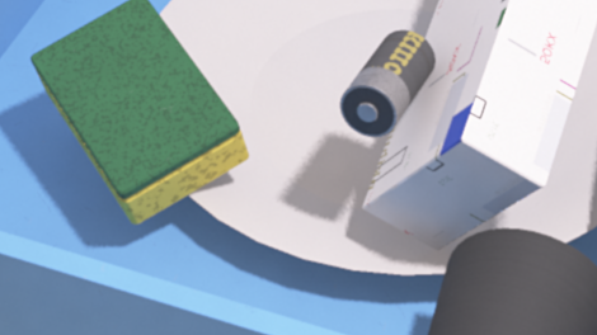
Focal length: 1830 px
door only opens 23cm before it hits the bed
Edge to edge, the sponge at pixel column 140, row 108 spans 6.3cm.
